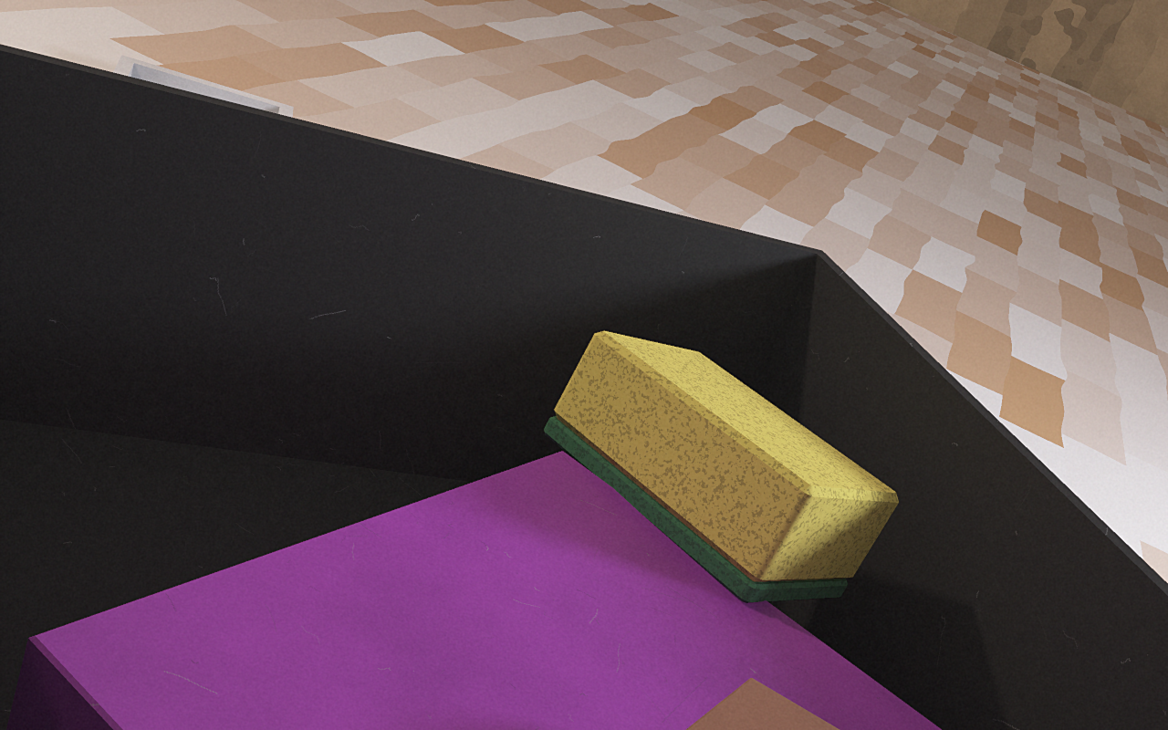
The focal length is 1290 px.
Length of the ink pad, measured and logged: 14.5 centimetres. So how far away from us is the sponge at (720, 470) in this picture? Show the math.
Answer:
Actual size ≈ 9.9 cm
Edges: (574, 372), (855, 572)
Size in pixels = √((855 − 574)² + (572 − 372)²) = 345 px
Distance = focal length × actual size ÷ size in pixels = 1290 × 9.9 ÷ 345 = 37.0 cm
